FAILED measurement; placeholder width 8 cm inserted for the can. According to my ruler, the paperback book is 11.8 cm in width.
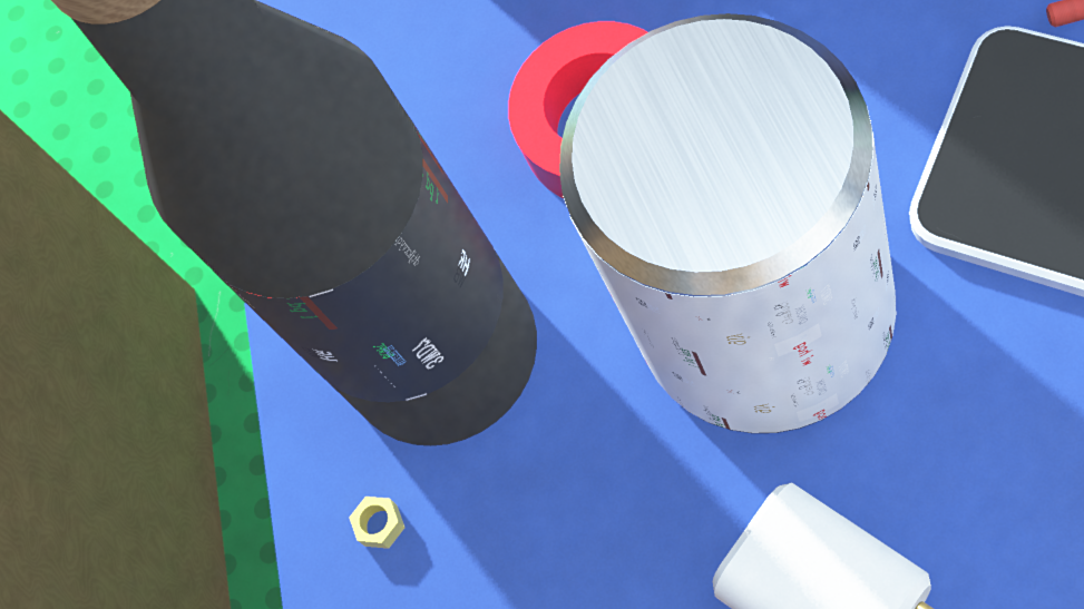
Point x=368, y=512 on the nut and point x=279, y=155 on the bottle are 16.4 cm apart.
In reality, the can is 7 cm wide.
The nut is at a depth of 49.2 cm.
